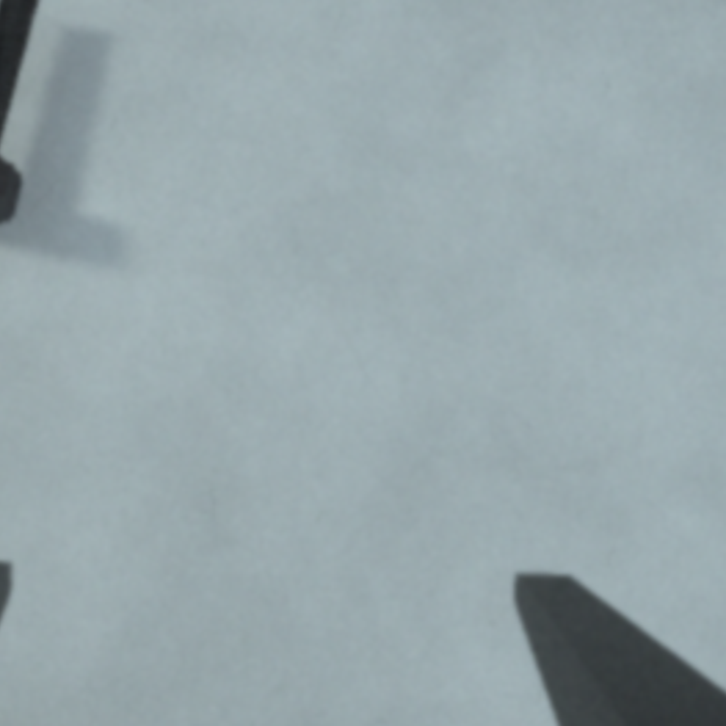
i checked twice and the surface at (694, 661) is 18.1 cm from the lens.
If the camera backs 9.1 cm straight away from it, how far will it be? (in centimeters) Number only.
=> 27.2
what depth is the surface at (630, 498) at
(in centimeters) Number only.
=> 18.8
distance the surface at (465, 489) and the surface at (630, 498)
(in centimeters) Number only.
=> 3.3
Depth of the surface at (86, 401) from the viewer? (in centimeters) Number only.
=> 17.4
